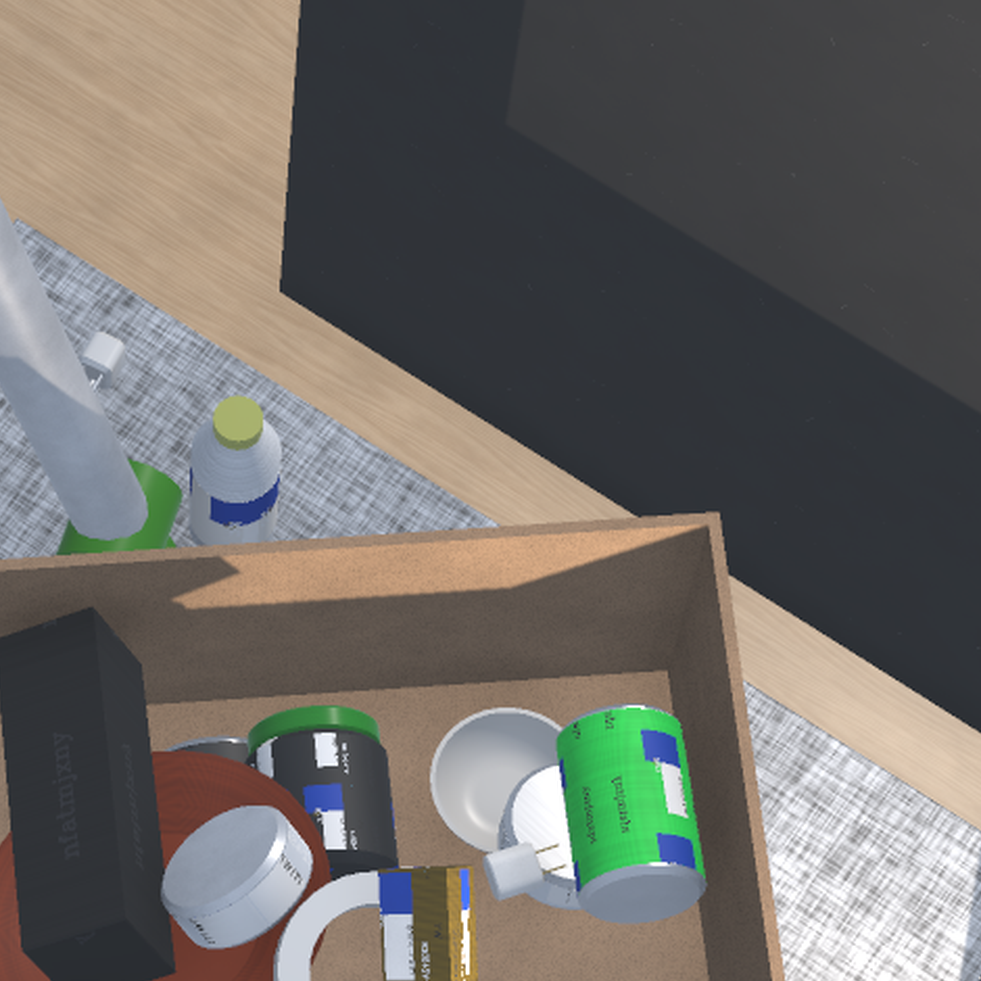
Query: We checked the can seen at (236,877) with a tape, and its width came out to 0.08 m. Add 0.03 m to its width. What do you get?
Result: 0.11 m
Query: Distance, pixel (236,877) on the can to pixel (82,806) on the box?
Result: ~0.09 m
